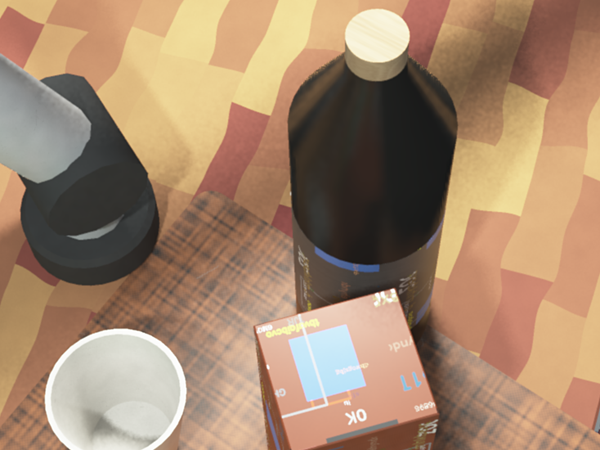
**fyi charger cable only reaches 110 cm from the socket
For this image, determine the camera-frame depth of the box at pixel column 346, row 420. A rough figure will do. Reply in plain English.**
It's about 69 cm away.

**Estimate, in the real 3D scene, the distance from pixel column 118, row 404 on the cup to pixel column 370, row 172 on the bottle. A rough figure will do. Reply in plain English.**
That's roughly 29 cm.

